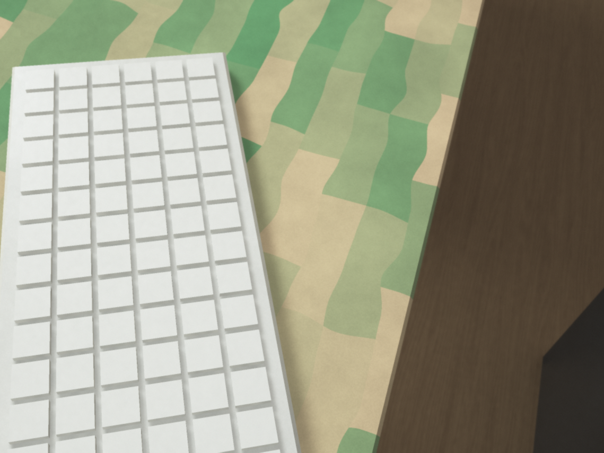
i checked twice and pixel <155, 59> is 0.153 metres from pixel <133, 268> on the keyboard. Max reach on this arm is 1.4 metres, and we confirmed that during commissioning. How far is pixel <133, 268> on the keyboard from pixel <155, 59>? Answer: 0.153 metres
